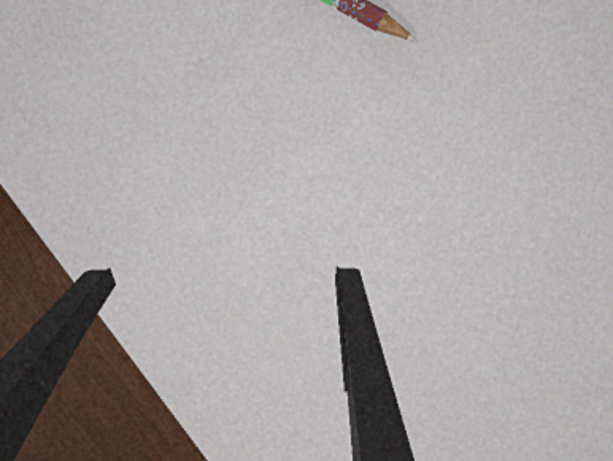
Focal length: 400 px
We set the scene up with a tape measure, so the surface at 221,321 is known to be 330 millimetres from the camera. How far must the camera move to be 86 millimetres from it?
244 millimetres

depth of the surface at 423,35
approximately 256 millimetres

